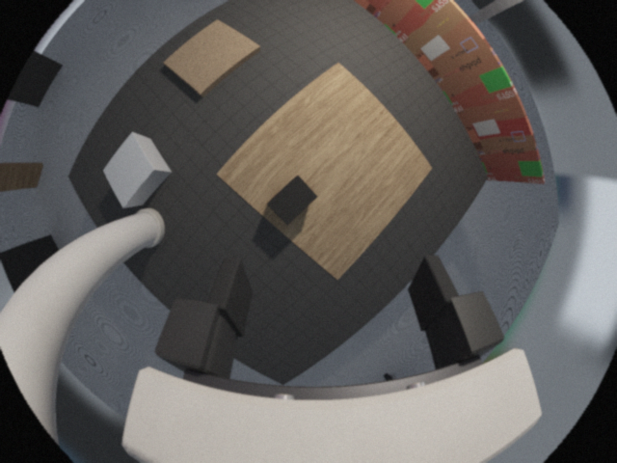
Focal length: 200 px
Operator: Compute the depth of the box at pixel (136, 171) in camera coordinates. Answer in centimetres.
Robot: About 28.7 centimetres.
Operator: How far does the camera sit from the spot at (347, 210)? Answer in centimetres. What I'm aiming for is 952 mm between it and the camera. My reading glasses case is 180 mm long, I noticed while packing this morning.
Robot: Roughly 45 centimetres.
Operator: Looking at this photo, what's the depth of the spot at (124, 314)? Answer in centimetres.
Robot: Somewhere near 110.8 centimetres.
